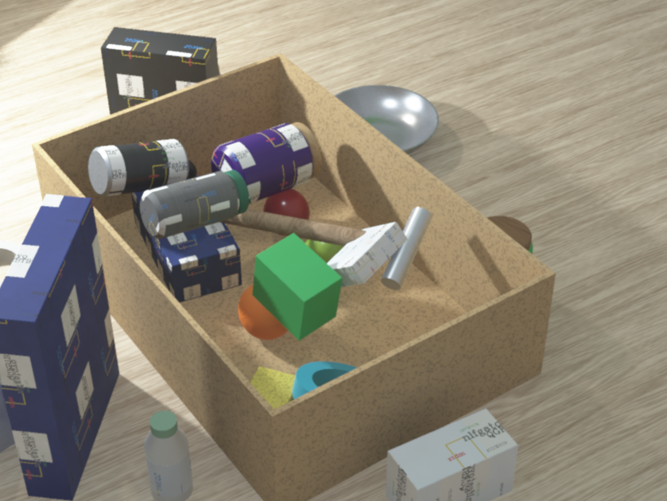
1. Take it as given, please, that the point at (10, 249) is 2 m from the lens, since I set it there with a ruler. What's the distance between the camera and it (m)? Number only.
2
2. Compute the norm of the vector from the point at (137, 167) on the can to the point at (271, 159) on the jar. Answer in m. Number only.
0.2
